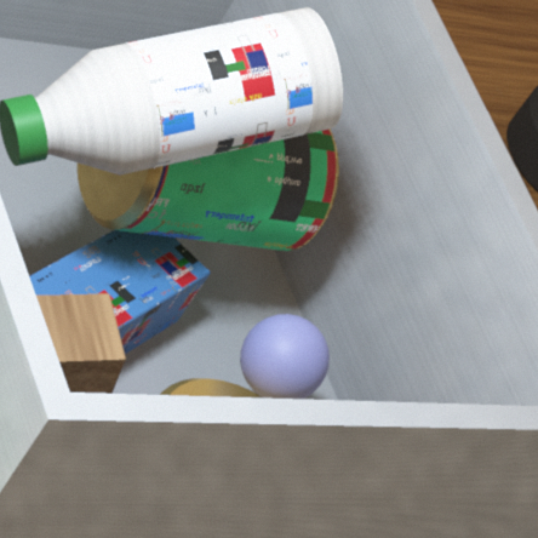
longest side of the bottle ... 15 cm
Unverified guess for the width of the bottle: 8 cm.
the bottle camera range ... 108 cm
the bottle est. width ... 6 cm
